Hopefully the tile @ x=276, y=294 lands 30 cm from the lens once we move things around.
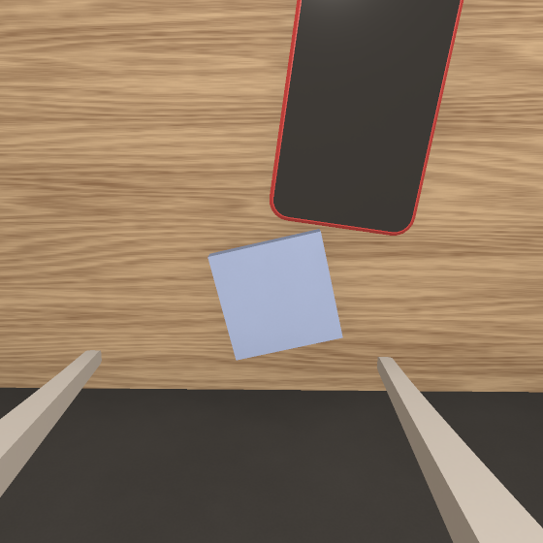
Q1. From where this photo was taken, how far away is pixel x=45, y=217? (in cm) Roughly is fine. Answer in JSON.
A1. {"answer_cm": 23}

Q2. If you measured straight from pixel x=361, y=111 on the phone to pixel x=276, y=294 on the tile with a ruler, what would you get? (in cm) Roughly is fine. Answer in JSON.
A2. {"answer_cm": 10}

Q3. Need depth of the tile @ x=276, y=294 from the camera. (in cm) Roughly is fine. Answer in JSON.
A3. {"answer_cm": 23}

